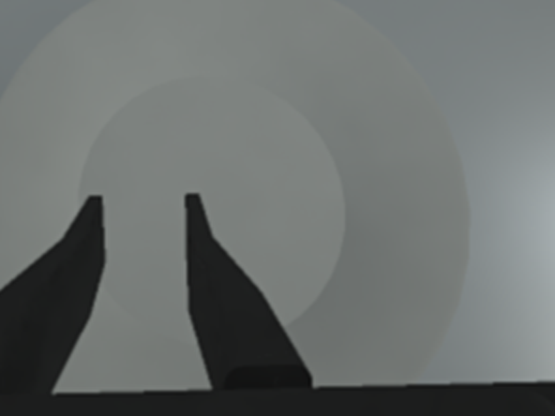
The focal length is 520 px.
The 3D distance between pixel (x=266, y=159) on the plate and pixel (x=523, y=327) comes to 0.12 m.
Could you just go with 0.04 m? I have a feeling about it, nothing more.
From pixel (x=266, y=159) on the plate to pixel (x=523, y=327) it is 0.12 m.
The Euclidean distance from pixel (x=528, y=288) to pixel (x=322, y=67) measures 0.12 m.
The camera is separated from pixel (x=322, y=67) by 0.2 m.
